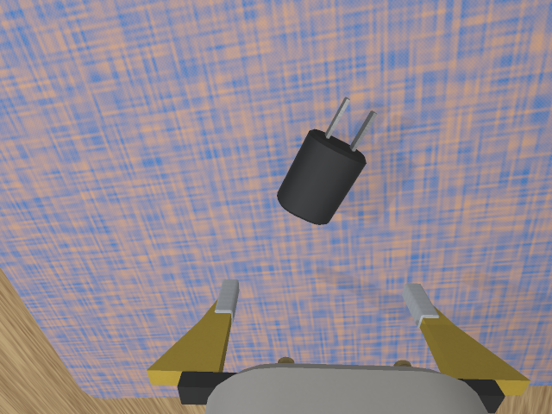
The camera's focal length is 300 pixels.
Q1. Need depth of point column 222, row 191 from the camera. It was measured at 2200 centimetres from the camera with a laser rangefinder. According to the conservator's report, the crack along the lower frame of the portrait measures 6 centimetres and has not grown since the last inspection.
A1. I think there's been a mix-up: it looks like 15.9 centimetres, not 2200 centimetres.

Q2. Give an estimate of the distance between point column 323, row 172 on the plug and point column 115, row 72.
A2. 10.6 centimetres

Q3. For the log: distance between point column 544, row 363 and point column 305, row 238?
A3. 18.5 centimetres

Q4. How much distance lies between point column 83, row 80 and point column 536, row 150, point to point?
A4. 21.5 centimetres

